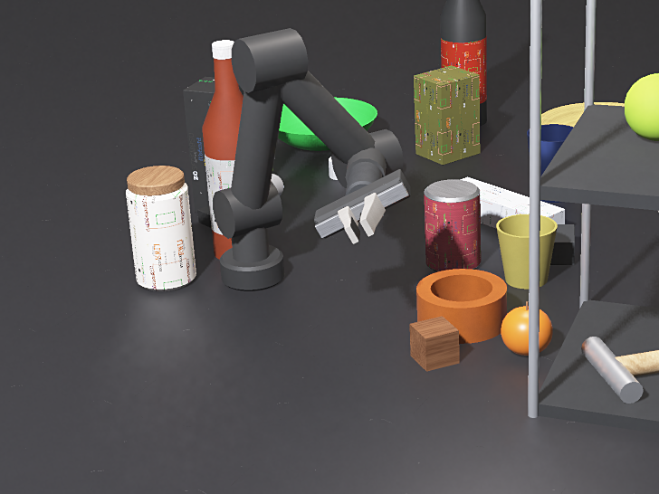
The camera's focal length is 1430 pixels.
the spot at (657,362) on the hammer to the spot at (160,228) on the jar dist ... 2.2 feet
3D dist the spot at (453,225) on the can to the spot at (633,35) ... 3.9 feet
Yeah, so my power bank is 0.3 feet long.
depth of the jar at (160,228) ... 6.1 feet
